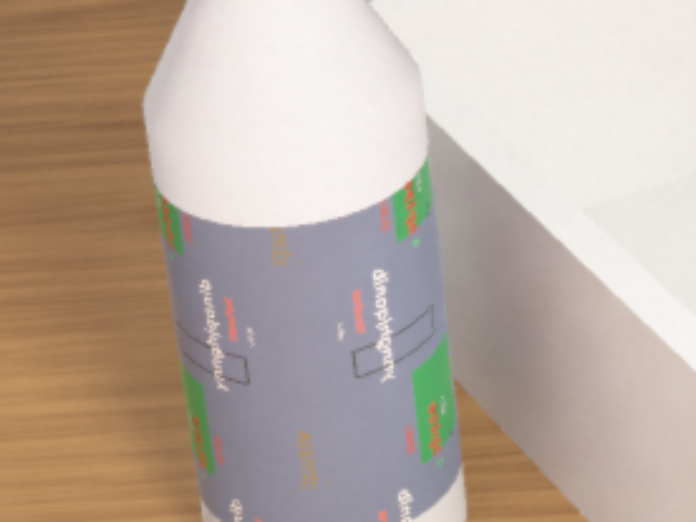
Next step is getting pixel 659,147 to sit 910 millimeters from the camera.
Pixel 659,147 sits 1061 millimeters from the camera.
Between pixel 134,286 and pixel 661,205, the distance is 138 millimeters.
